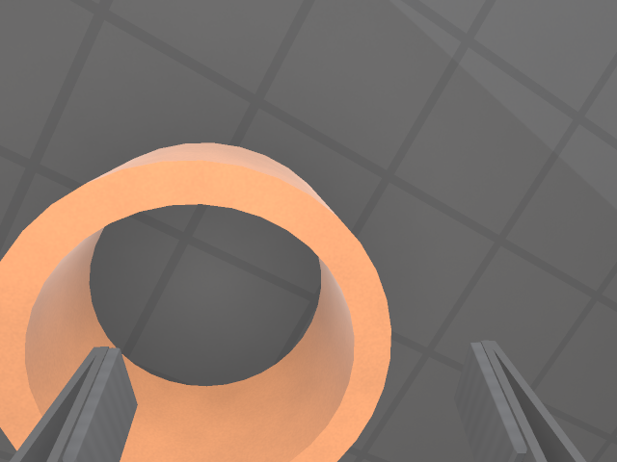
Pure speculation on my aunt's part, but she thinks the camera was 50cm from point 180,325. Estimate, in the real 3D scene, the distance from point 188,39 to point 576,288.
roughly 16.3cm
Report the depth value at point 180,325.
roughly 15.9cm
